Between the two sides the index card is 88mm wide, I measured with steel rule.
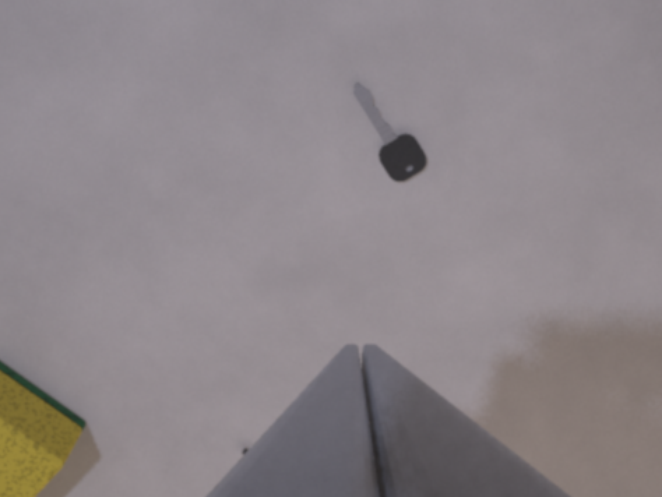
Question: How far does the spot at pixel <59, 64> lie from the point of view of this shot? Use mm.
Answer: roughly 348mm

